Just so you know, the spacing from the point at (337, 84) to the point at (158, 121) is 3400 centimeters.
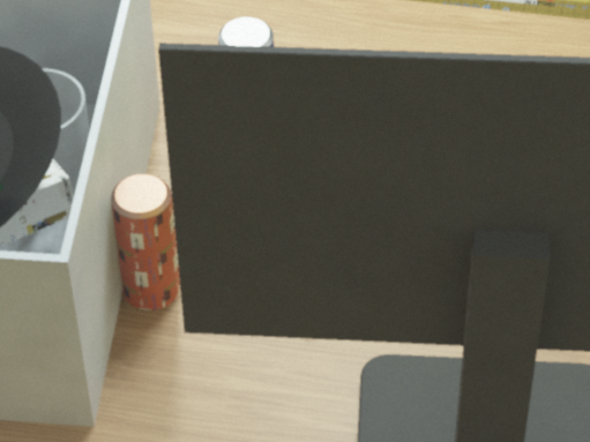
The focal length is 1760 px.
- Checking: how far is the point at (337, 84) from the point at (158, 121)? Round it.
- I think there's been a mix-up: it looks like 60 centimeters, not 3400 centimeters.
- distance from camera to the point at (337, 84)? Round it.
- around 121 centimeters
